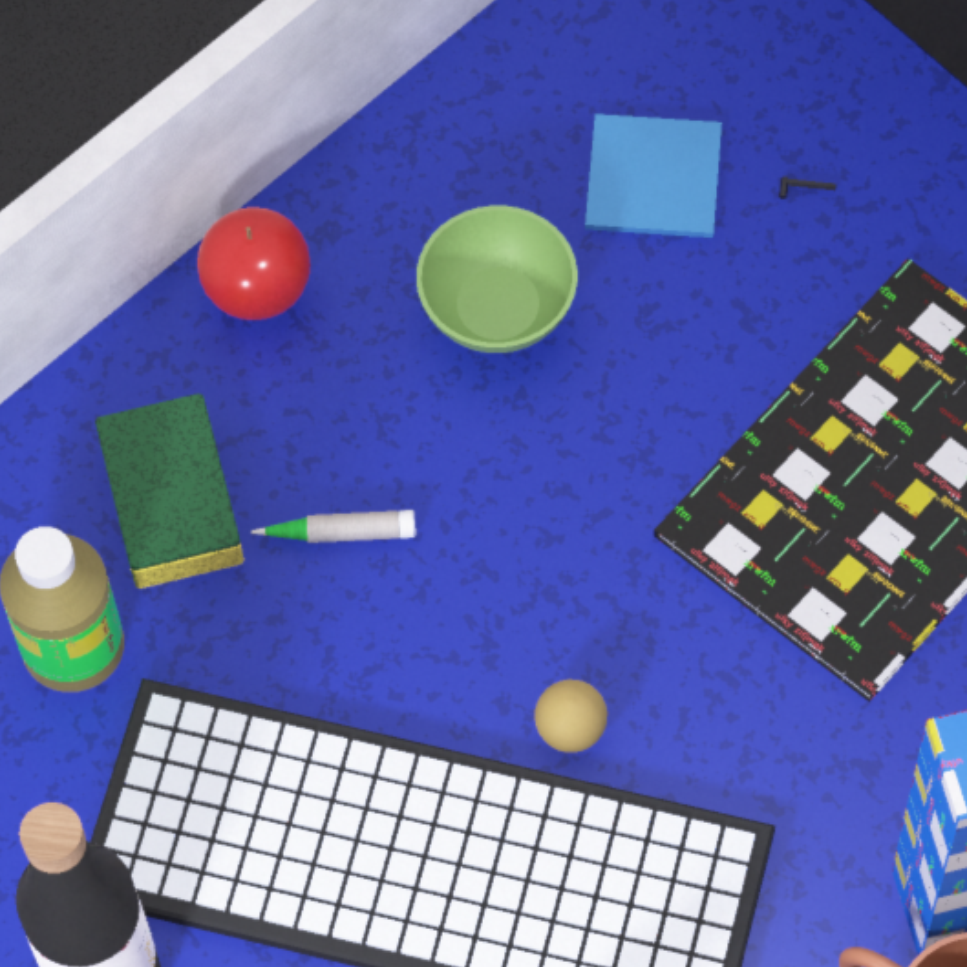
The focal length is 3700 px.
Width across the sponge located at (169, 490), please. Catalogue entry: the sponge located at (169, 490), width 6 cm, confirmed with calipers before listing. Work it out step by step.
Actual span ~ 6.0 cm (your figure)
So the width is 6.0 cm.
